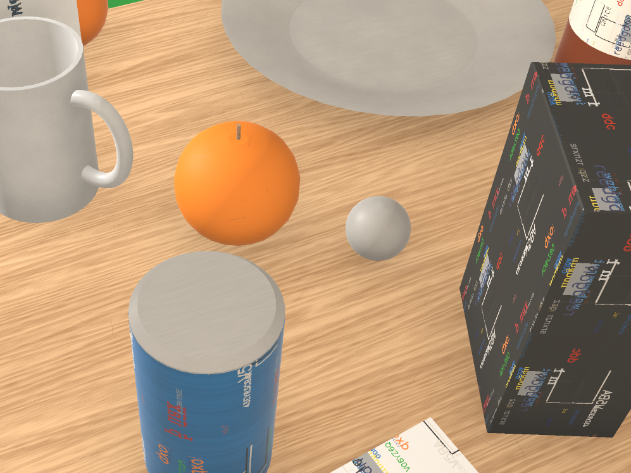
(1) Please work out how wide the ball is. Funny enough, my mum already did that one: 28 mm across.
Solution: 28 mm
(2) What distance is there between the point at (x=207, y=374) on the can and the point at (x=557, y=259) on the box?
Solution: 113 mm
